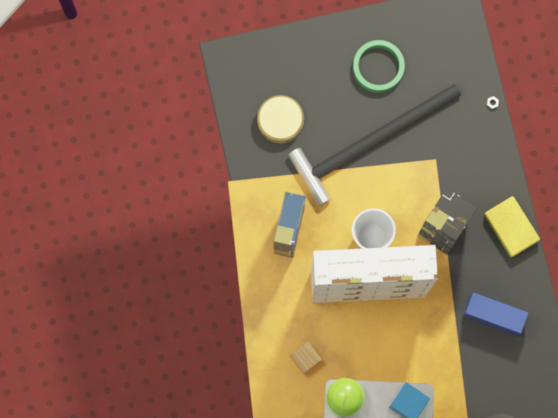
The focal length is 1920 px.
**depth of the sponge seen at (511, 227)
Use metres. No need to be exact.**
Close to 3.5 meters.

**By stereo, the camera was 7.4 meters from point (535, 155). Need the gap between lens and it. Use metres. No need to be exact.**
The depth is 7.4 meters.

